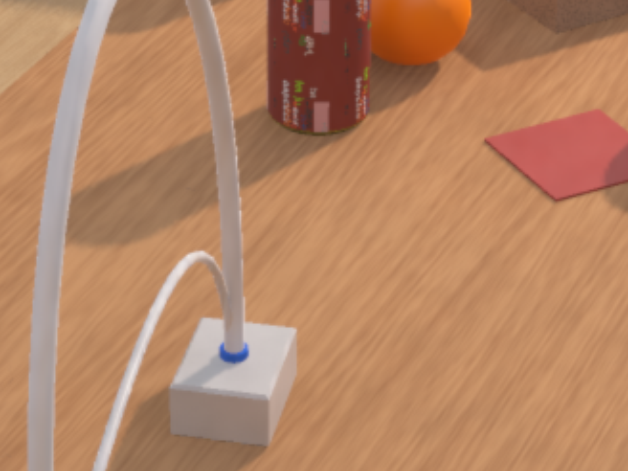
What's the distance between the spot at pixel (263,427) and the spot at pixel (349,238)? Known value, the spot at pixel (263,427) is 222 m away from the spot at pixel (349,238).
Roughly 222 millimeters. The 222 m figure must have the wrong number or unit.
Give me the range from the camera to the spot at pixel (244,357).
About 1495 millimeters from the camera.
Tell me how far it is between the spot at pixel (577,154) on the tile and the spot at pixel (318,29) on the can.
Roughly 182 millimeters in a straight line.
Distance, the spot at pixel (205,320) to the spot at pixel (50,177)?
Estimated: 417 millimeters.
